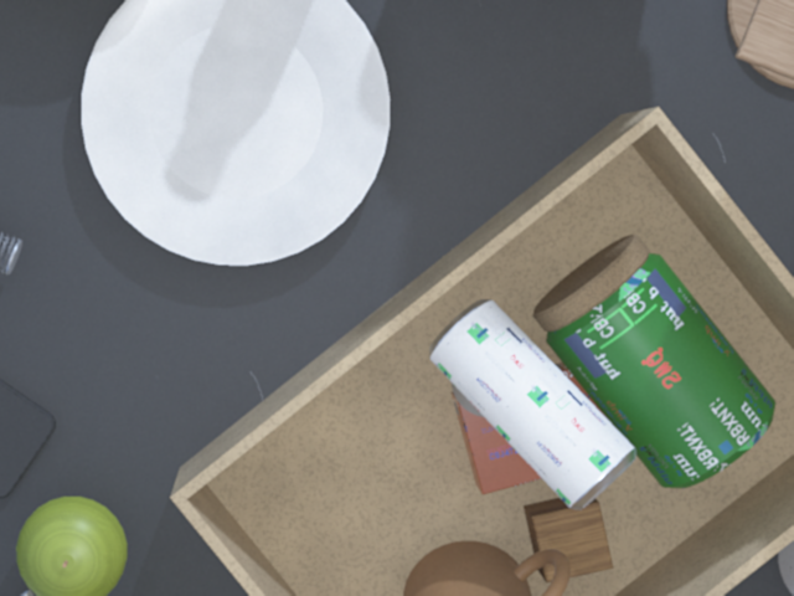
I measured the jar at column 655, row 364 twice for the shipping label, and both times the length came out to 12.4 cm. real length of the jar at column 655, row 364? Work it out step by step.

Physical size ≈ 12.4 cm (from the question)
There's nothing to calculate: the length is 12.4 cm.
